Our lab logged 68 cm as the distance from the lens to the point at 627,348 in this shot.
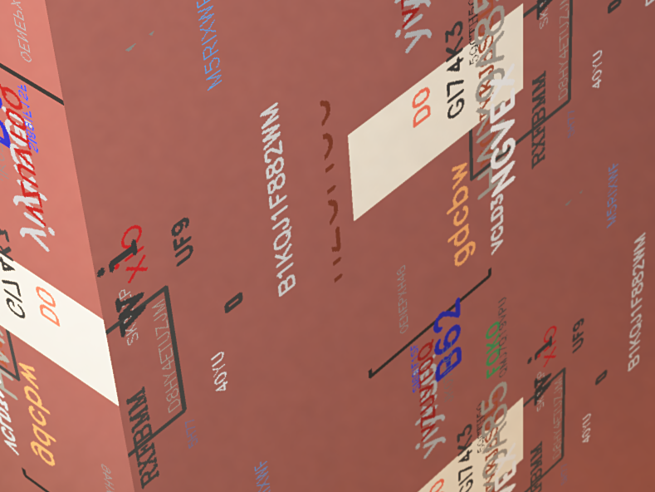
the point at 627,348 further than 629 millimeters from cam Yes.
